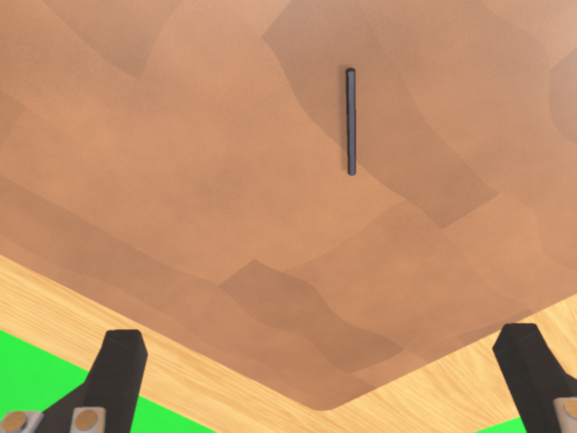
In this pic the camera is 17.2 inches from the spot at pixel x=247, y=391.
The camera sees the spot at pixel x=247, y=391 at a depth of 17.2 inches.
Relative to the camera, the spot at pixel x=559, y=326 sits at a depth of 15.3 inches.
